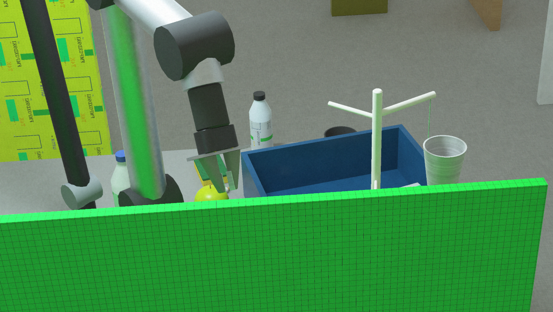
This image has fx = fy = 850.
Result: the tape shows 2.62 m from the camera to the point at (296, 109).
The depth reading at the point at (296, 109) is 2.62 m.
